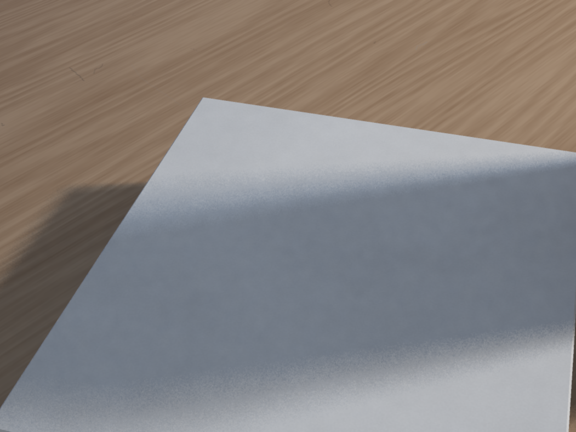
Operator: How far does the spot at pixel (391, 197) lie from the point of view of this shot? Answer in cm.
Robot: Approx. 36.9 cm
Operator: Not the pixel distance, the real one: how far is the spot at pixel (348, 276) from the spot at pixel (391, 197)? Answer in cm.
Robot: Approx. 5 cm
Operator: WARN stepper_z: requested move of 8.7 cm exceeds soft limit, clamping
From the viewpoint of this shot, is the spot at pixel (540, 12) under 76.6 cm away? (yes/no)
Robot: Yes
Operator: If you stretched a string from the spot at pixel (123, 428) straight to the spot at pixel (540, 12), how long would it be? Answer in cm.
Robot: Approx. 42.4 cm
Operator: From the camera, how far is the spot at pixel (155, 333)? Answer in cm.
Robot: Approx. 31.5 cm
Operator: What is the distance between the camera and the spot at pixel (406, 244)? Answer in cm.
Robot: Approx. 34.7 cm
